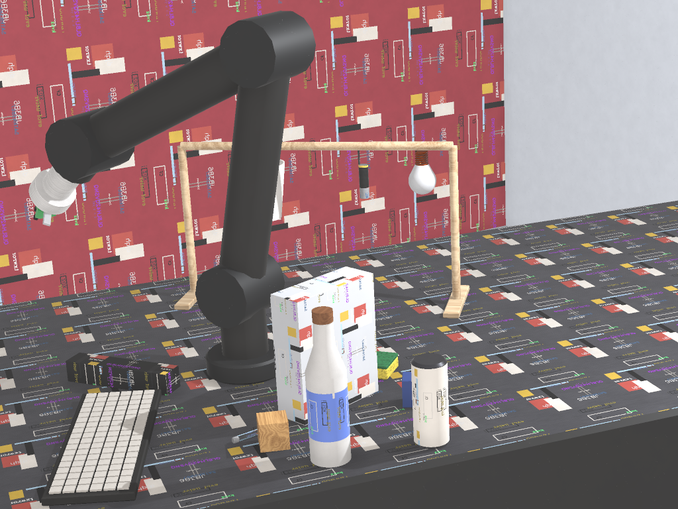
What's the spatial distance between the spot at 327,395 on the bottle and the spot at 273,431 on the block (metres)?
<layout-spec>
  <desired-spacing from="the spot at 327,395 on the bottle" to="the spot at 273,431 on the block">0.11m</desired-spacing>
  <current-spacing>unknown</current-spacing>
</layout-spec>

0.13

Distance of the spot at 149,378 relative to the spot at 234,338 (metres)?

0.16

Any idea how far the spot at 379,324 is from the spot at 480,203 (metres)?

3.74

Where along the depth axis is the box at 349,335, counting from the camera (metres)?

2.01

